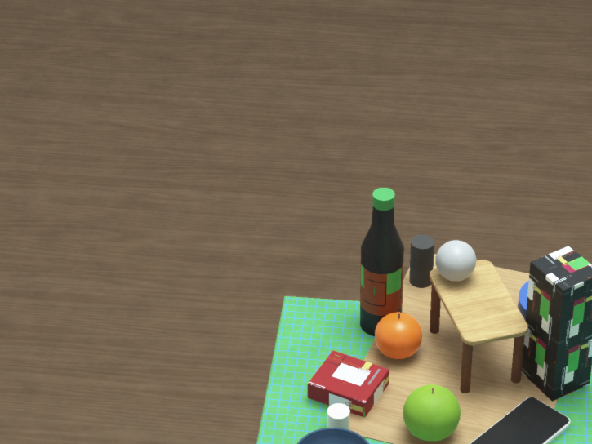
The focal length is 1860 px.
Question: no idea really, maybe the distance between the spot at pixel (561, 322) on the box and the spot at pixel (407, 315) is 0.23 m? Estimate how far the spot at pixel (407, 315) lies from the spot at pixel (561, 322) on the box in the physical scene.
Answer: 0.24 m.

